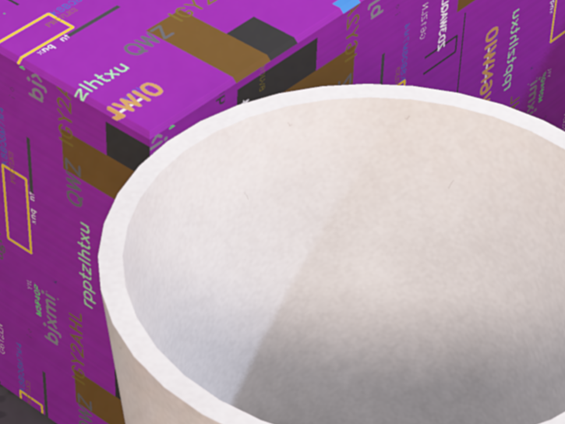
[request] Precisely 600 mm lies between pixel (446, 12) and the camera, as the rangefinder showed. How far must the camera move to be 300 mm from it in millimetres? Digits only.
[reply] 300
